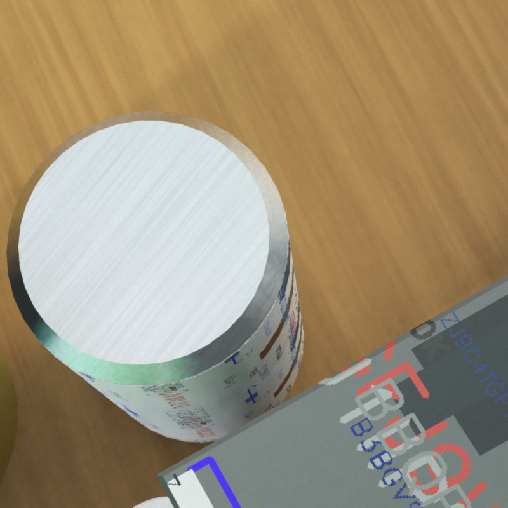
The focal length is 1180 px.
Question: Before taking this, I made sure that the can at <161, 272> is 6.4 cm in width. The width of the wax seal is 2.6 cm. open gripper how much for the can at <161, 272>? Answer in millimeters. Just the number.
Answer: 64

